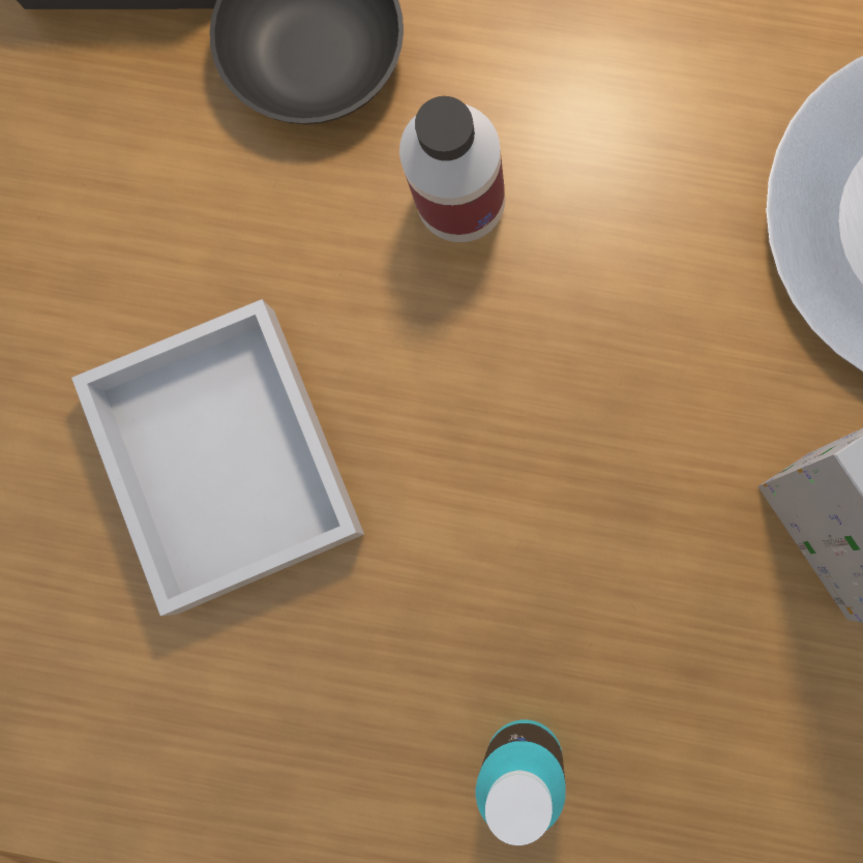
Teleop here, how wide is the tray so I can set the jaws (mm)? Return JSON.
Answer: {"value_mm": 121}
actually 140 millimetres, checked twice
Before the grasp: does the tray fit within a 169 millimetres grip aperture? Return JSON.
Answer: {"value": true}
